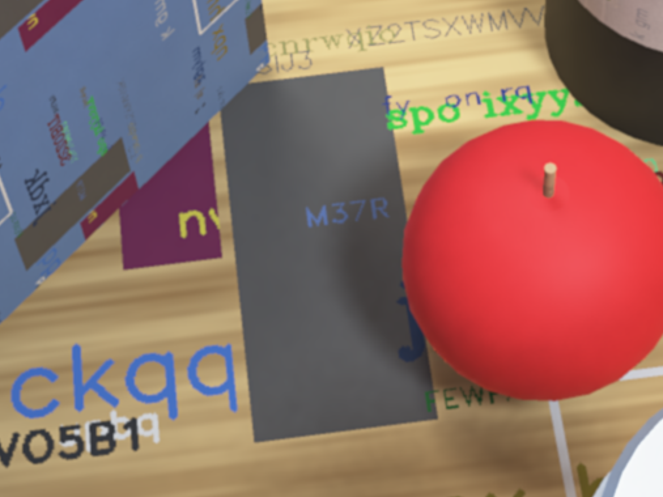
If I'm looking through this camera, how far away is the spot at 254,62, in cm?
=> 51
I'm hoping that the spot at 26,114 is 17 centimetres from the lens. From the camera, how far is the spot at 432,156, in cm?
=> 50
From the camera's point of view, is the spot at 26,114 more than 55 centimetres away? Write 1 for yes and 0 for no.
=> 0
